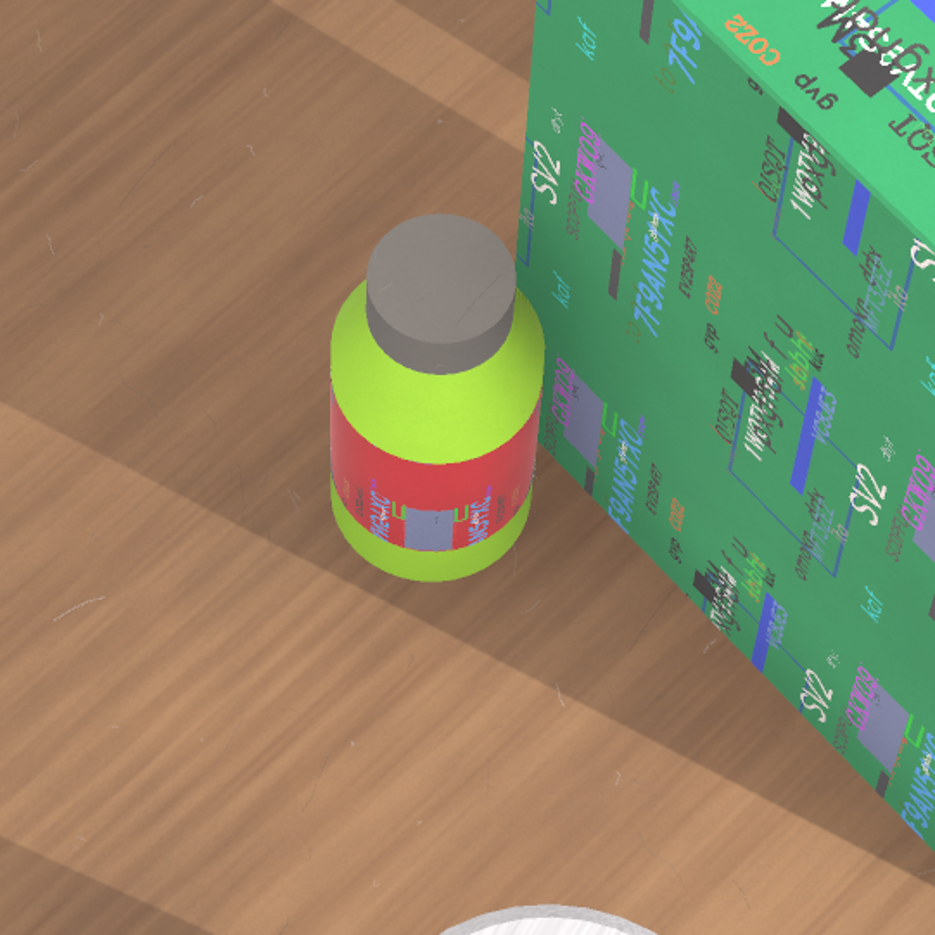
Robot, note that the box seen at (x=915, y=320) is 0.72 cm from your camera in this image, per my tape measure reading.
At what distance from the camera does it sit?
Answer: 0.72 cm can't be right. It looks like about 0.72 metres.
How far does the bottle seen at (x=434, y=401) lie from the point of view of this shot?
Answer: 0.82 metres.
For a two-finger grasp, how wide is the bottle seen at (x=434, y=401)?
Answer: 0.04 metres.
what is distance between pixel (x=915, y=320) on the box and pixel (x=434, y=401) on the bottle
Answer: 0.14 metres.
